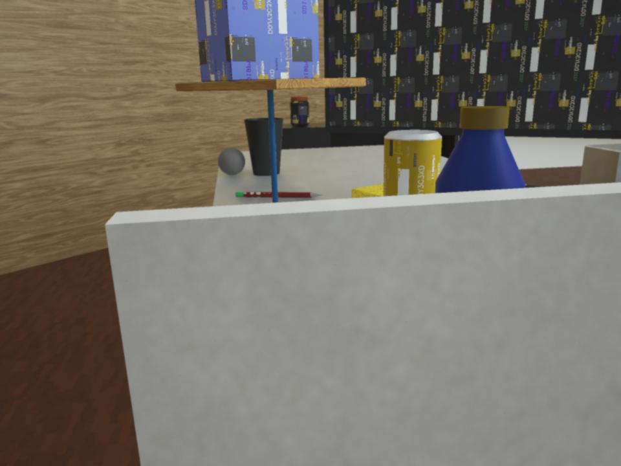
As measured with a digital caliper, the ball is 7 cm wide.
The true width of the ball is 7 cm.
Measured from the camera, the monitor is 95.6 cm away.
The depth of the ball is 132 cm.
